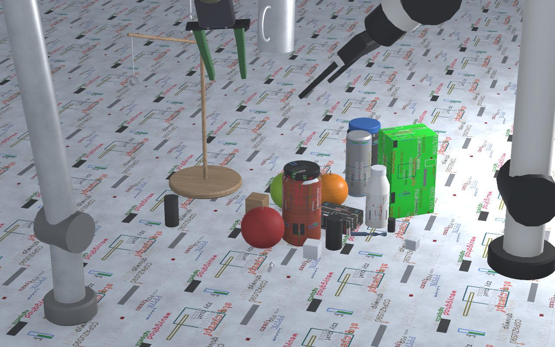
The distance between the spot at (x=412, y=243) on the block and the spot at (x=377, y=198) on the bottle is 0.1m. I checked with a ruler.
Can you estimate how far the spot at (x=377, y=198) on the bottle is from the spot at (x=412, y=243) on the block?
0.1m
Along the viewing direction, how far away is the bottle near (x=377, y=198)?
1.82m
